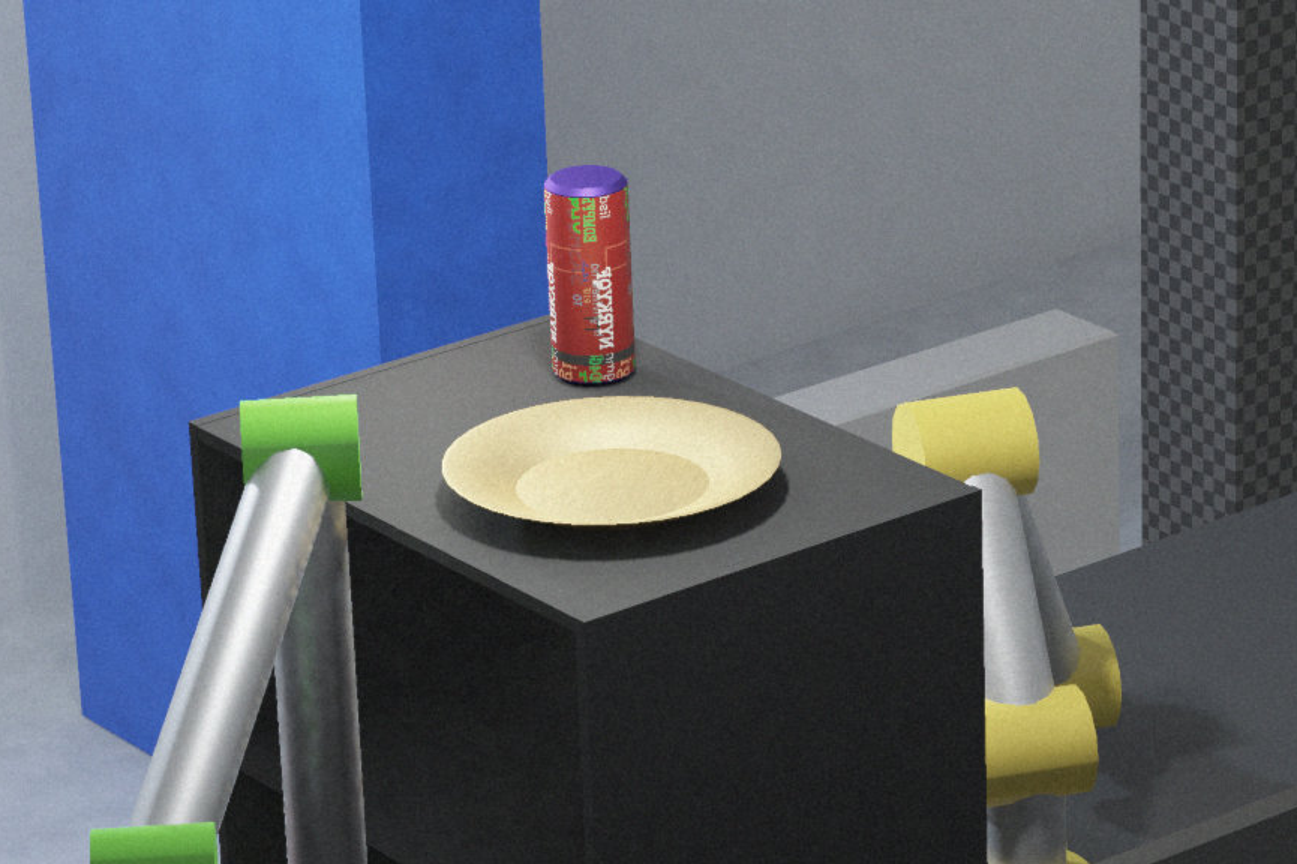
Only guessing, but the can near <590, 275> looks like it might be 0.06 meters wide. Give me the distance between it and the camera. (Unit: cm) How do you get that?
Physical size: about 5.1 cm
Edges: (549, 277), (630, 274)
Apparent size = sqrt((630 - 549)^2 + (277 - 274)^2) = 81 px
Focal length: about 5830 px
Depth = focal length * physical size / apparent size = 5830 * 5.1 / 81 = 367.1 cm
